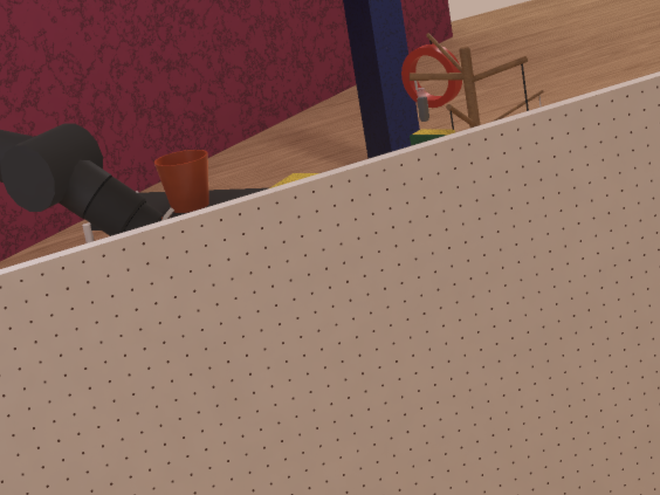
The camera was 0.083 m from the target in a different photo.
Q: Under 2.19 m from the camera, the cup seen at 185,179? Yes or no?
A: No
